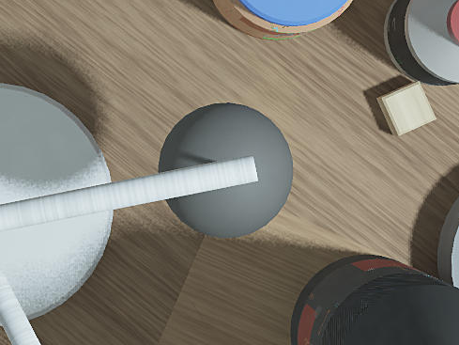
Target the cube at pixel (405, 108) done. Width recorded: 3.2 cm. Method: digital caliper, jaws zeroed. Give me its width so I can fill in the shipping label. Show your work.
Actual size ≈ 3.2 cm (your figure)
So the width is 3.2 cm.
